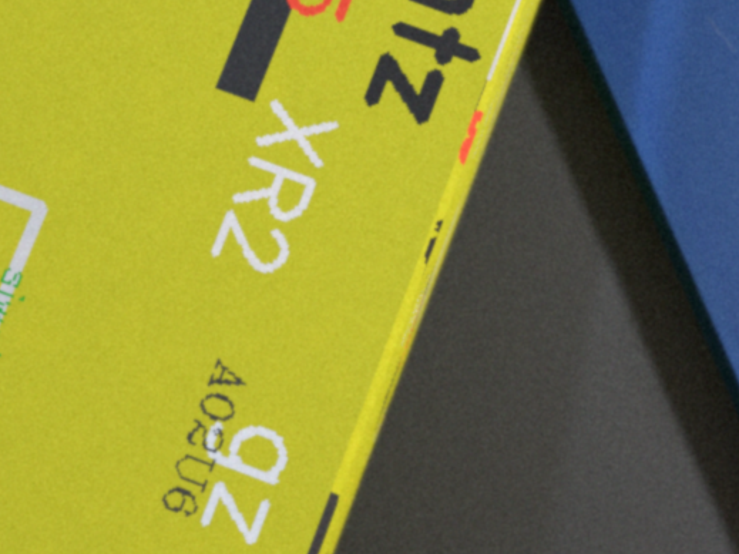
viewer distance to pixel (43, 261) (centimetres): 15.2
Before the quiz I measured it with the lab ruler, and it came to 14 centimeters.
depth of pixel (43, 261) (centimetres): 14
